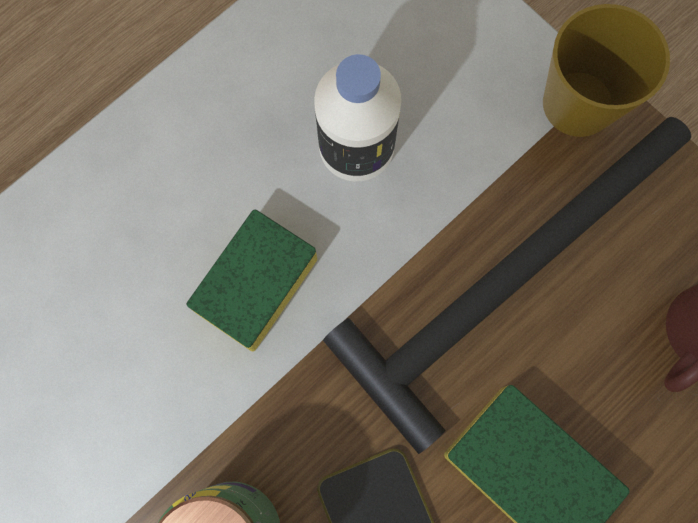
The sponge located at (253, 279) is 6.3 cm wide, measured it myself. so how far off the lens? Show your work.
Physical size = 6.3 cm, as given
Opposite edges: (219, 255), (287, 302)
Apparent size = sqrt((287 - 219)**2 + (302 - 255)**2) = 83 px
Focal length ~ 820 px
Distance = focal length * physical size / apparent size = 820 * 6.3 / 83 = 62.2 cm
